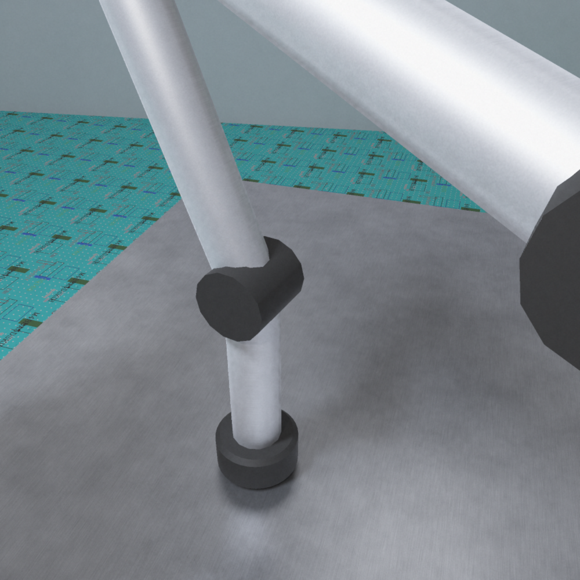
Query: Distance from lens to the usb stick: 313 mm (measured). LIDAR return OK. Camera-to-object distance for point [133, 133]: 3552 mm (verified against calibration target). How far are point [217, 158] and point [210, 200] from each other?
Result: 26 mm
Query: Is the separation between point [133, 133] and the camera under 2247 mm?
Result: no
